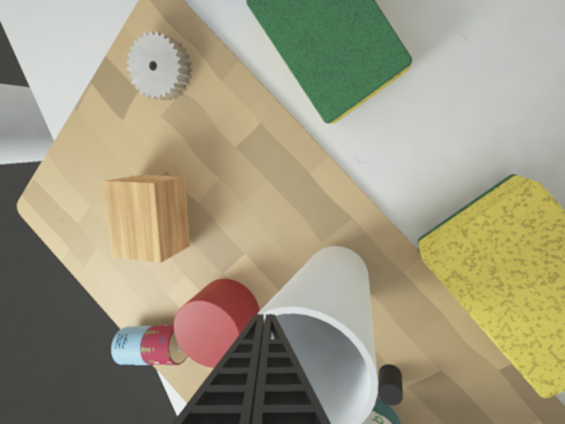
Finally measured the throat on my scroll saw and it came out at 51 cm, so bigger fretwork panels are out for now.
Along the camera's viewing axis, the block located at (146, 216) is 25 cm out.
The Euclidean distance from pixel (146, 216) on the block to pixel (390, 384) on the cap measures 21 cm.
